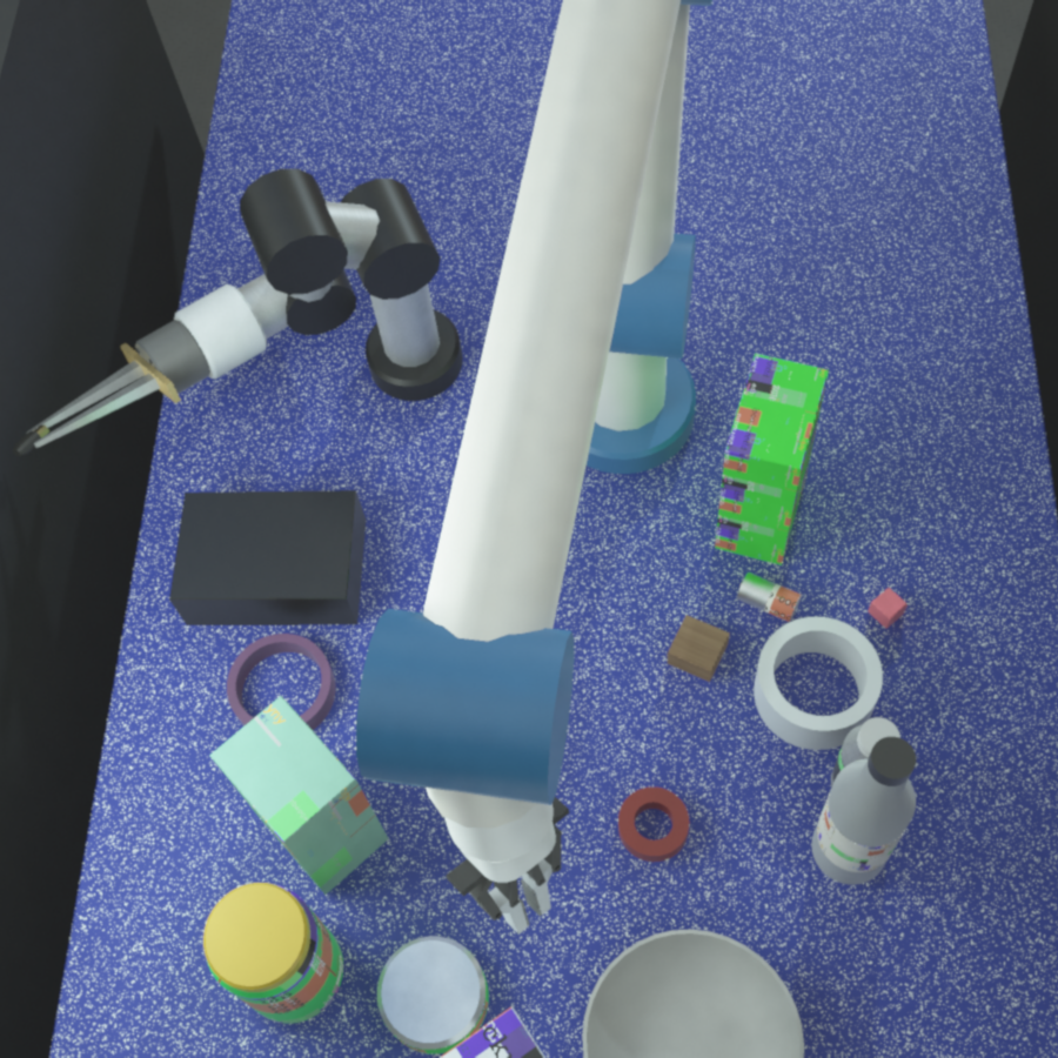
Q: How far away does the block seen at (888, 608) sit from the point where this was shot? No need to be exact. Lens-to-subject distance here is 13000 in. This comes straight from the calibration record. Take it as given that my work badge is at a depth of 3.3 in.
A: That 13000 in doesn't fit this picture. I'd estimate 50 in.
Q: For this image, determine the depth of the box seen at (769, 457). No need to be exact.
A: The box seen at (769, 457) sits about 46 in away.
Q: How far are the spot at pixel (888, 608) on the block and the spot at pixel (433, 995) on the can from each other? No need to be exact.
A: Estimated: 20 in.
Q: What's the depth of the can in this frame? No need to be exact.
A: The depth is 45 in.
